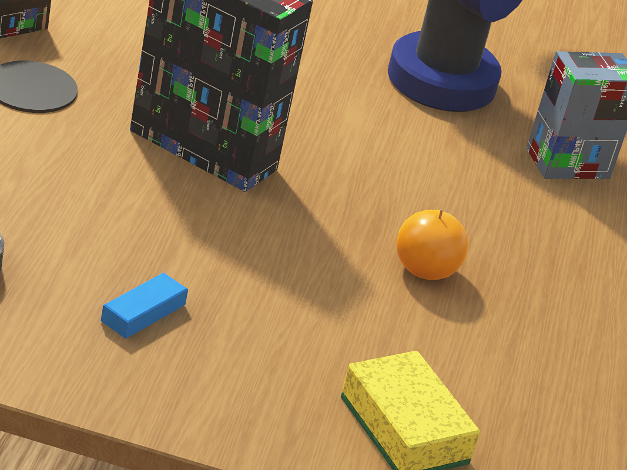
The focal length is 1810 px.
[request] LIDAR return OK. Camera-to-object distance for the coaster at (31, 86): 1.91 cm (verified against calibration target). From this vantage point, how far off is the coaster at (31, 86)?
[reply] Roughly 1.91 m. The 1.91 cm figure must have the wrong number or unit.
